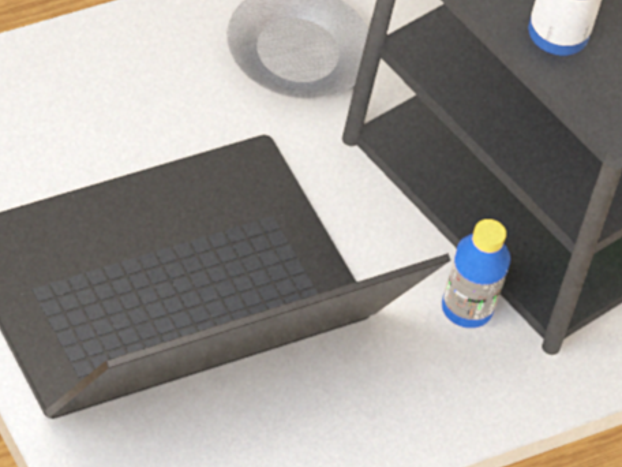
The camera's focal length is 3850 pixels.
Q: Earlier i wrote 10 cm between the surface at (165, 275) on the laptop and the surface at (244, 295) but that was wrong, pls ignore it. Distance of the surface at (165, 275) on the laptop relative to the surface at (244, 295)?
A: ~8 cm
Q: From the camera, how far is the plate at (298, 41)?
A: ~399 cm
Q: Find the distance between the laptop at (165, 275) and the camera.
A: ~378 cm
